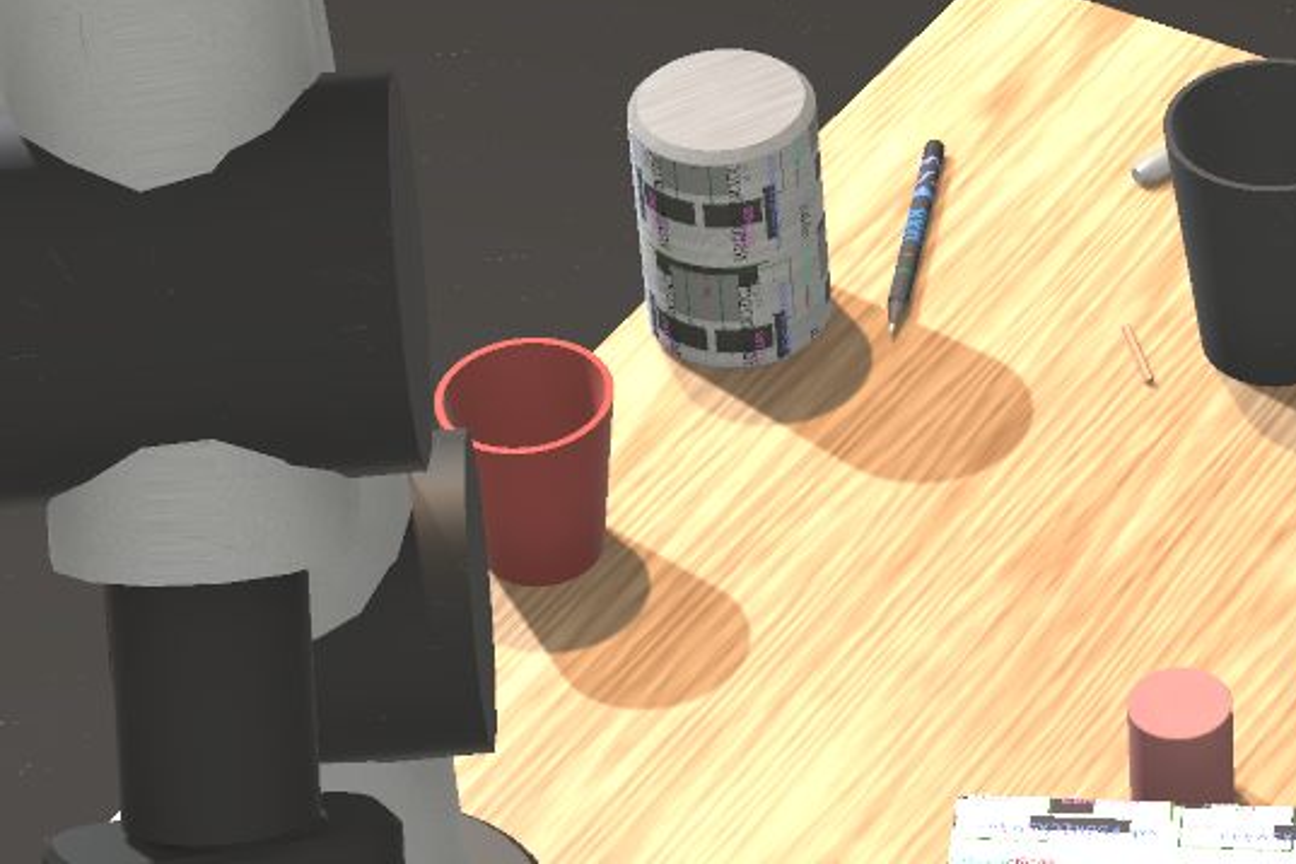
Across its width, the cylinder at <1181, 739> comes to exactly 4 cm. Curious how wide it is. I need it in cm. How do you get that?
Actual span = 4.0 cm (as stated)
No estimate is needed, so the answer is 4.0 cm.
